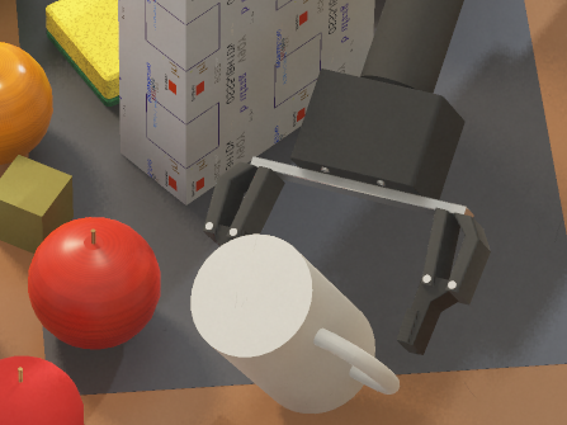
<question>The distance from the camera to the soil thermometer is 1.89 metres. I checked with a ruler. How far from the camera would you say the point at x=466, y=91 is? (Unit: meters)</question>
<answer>About 2.79 metres.</answer>
